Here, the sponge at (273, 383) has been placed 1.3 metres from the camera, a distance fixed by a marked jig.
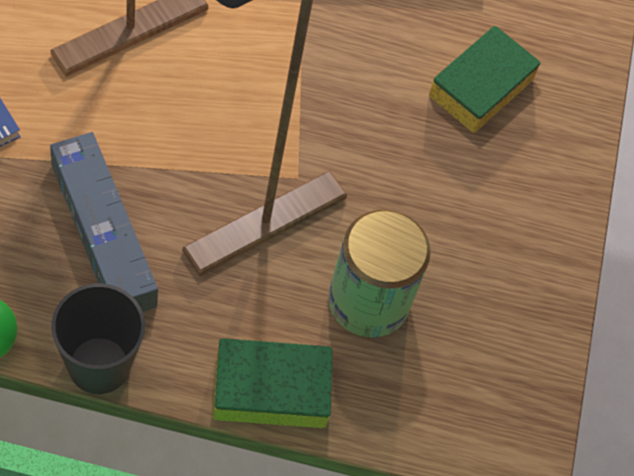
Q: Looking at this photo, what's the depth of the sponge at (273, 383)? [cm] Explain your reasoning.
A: Depth: about 130.0 cm (from the question)
No estimate is needed, so the answer is 130.0 cm.
